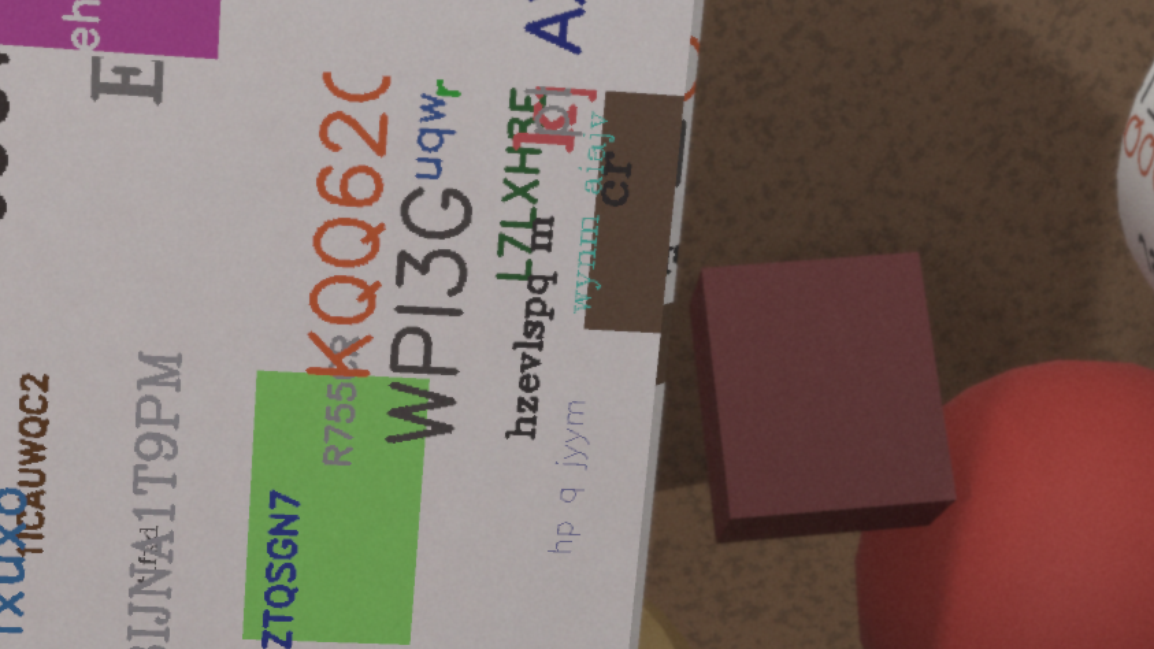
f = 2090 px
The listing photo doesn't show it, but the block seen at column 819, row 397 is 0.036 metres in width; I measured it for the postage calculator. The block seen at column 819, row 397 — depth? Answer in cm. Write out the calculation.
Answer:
Real span ≈ 3.6 cm (your figure)
Endpoints: (701, 409), (938, 382)
Apparent span = √((938 − 701)² + (409 − 382)²) = 239 px
Distance from the camera = focal length × real span / apparent span = 2090 × 3.6 / 239 = 31.5 cm
